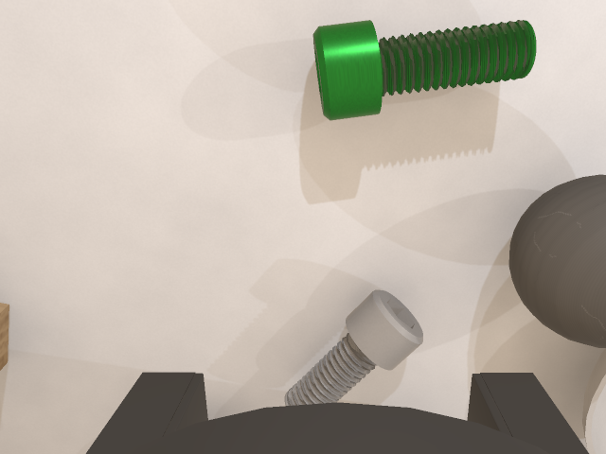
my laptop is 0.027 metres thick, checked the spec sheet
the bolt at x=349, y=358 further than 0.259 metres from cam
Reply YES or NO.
NO
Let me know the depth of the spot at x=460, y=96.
Estimated at 0.169 metres.
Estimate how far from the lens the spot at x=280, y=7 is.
Somewhere near 0.157 metres.
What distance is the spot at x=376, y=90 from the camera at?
Close to 0.139 metres.
